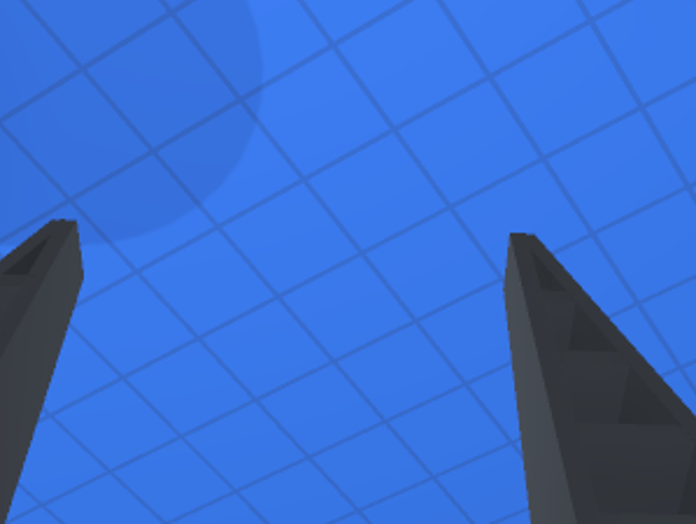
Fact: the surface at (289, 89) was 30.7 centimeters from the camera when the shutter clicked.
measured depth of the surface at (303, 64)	30.2 centimeters
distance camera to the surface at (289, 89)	30.7 centimeters
